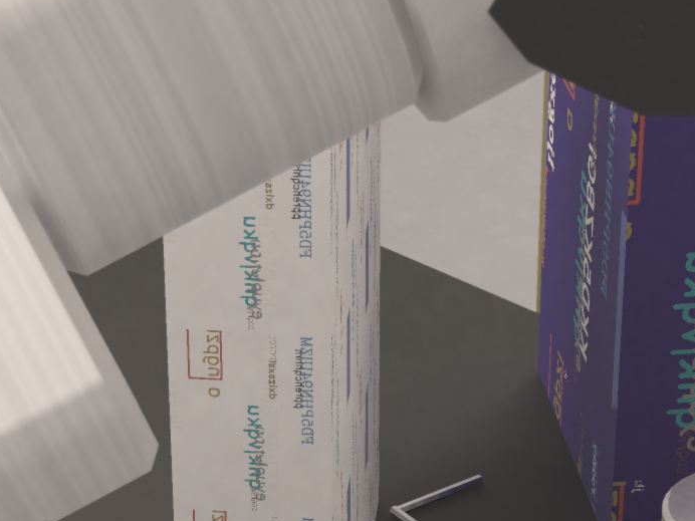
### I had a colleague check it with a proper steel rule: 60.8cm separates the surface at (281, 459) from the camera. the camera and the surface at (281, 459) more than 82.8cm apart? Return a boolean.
False

